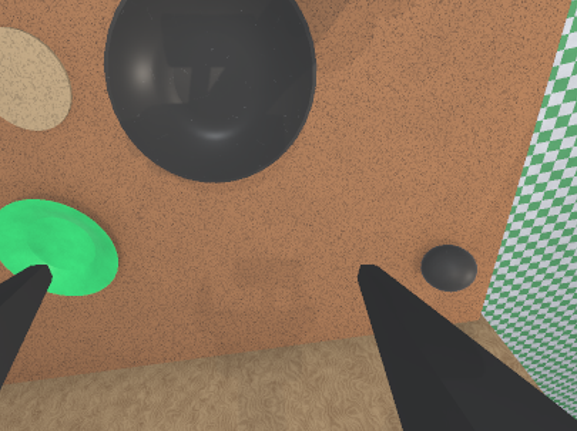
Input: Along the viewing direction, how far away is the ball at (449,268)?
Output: I'd estimate 405 millimetres.
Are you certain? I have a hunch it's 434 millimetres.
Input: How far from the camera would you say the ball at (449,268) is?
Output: Its depth is about 405 millimetres.
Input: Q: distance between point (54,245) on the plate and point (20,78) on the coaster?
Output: Just about 196 millimetres.
